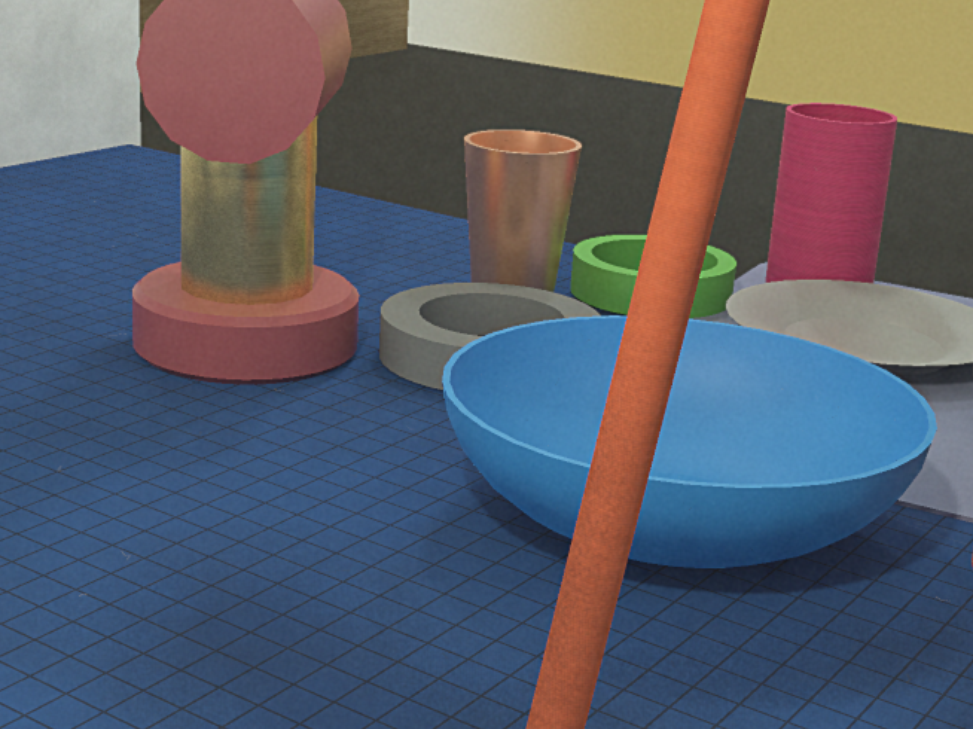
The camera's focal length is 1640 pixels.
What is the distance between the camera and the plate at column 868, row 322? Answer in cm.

94.9 centimeters

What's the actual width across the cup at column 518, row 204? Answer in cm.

5.7 centimeters

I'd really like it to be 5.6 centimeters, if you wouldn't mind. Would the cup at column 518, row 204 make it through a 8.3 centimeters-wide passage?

Yep

